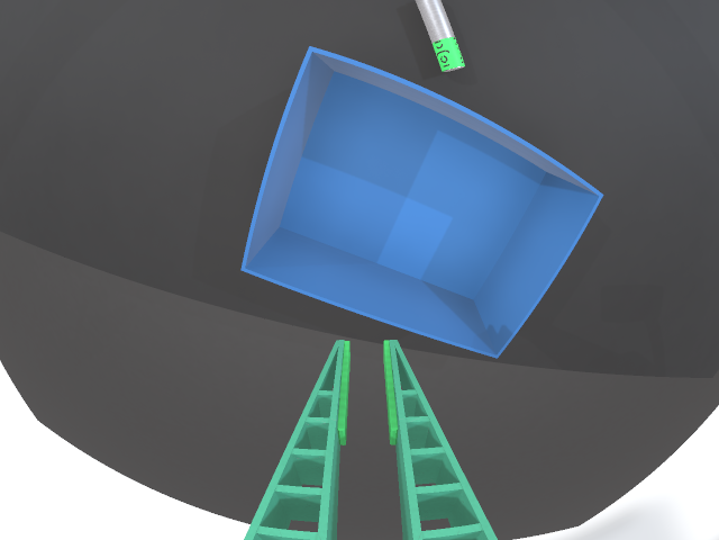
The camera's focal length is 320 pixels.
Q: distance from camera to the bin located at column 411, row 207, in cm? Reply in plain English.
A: Roughly 20.3 centimeters.
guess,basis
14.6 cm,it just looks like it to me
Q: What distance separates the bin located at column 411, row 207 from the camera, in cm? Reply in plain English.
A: It's roughly 20.3 centimeters from the lens.
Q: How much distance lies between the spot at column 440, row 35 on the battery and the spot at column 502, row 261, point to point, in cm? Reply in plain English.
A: Estimated: 15.3 centimeters.
